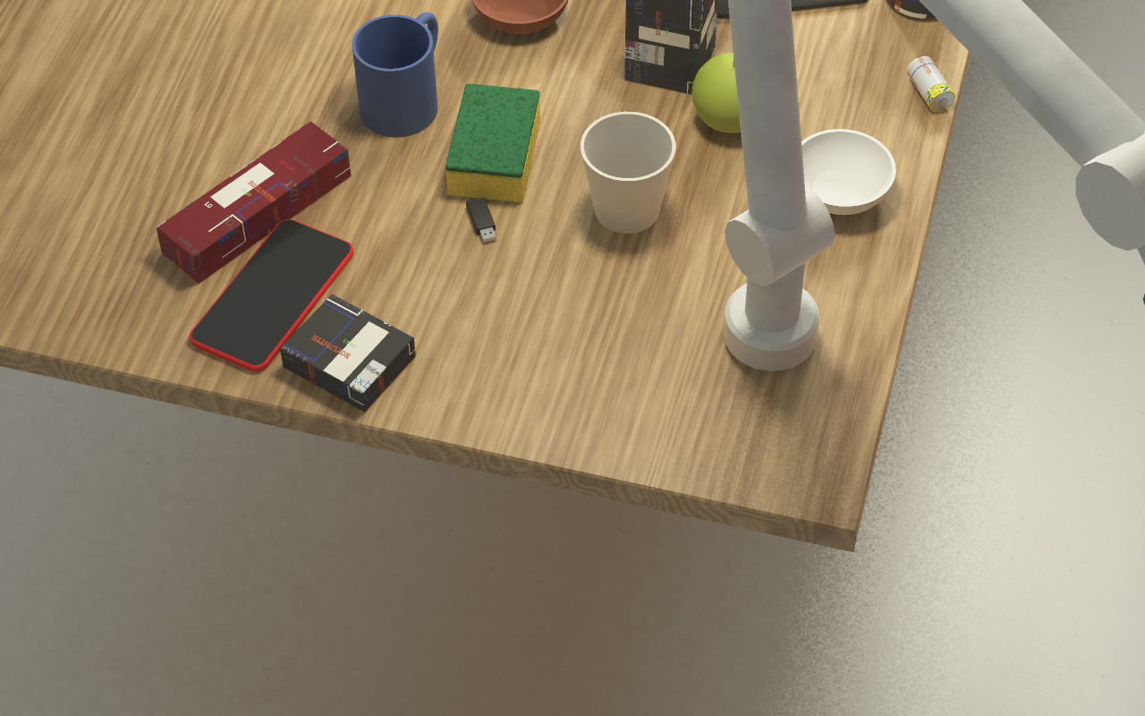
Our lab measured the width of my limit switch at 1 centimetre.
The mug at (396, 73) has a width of 7 centimetres.
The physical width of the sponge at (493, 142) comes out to 7 centimetres.
